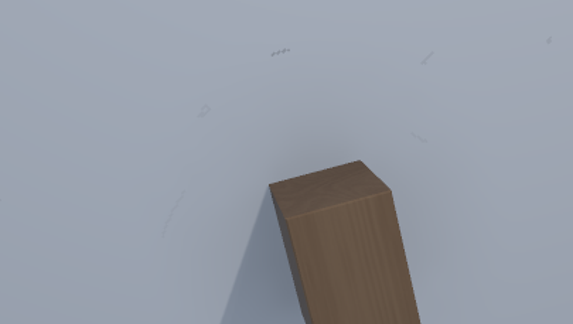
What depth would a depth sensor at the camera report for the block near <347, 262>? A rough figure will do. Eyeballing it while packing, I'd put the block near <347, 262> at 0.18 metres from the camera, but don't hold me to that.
About 0.23 metres

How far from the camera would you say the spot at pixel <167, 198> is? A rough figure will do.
About 0.26 metres

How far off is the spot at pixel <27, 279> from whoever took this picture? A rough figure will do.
About 0.26 metres

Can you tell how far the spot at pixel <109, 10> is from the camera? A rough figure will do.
About 0.25 metres

